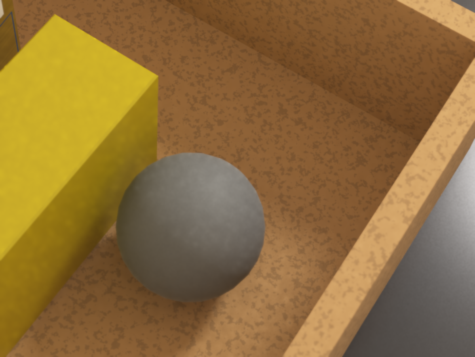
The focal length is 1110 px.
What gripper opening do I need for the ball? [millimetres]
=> 52mm
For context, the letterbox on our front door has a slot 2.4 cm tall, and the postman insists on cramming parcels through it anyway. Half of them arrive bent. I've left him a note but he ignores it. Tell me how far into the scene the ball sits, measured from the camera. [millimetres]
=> 366mm
